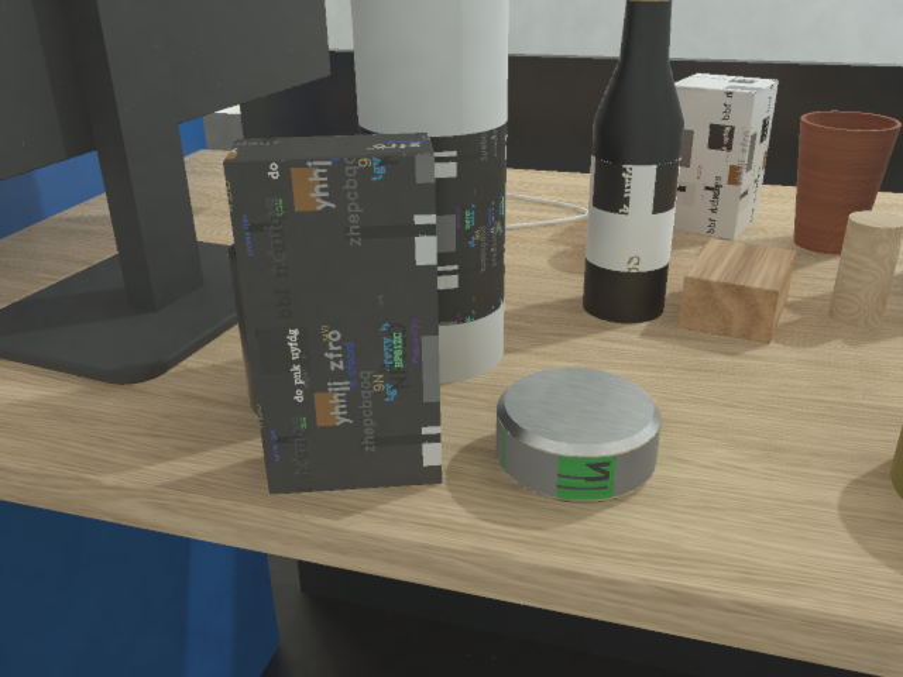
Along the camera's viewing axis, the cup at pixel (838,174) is 677 mm out.
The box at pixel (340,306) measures 88 mm across.
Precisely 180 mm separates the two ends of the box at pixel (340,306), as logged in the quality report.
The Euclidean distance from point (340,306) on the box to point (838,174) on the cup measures 499 mm.
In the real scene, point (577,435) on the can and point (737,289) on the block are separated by 222 mm, point to point.
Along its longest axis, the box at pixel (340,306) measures 180 mm.
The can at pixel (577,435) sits 418 mm from the camera.
